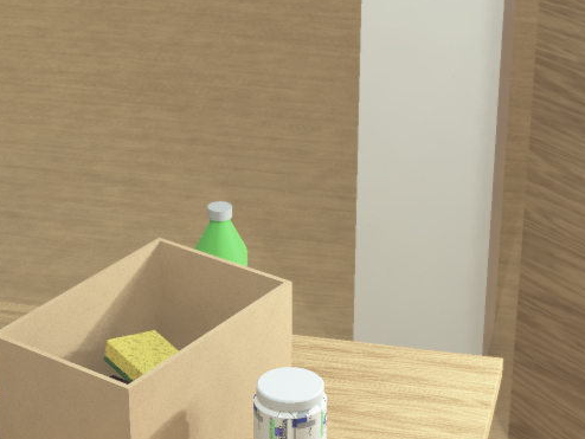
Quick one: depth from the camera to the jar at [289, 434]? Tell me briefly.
Roughly 1.99 metres.

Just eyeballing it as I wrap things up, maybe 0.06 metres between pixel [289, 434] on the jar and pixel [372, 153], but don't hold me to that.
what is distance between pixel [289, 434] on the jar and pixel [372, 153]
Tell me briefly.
Estimated: 1.96 metres.

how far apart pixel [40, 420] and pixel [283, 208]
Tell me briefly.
About 2.9 metres.

